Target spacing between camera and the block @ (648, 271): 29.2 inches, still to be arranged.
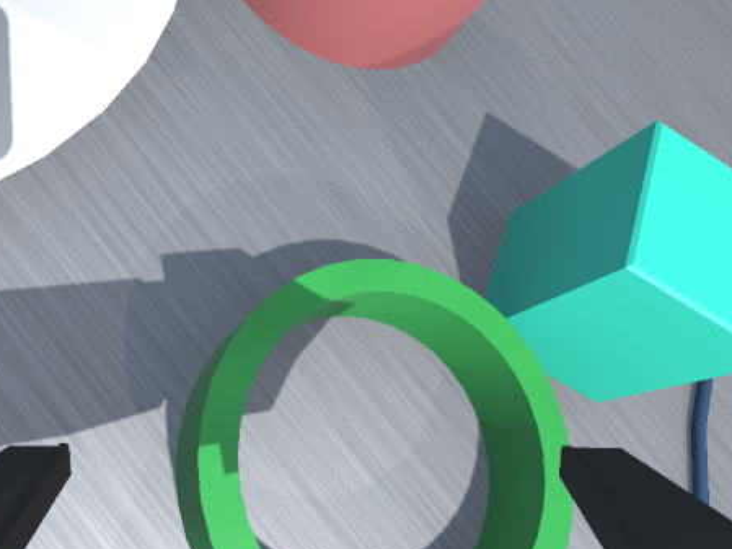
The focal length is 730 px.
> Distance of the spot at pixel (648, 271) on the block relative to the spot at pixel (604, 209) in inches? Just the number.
1
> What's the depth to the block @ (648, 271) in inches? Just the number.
6.4
